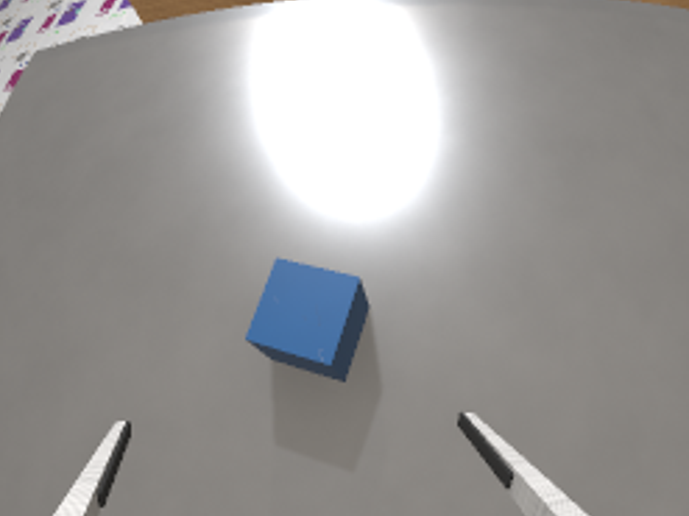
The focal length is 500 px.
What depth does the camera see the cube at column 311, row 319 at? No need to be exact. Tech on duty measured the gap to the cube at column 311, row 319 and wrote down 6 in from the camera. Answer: That's 6 in.
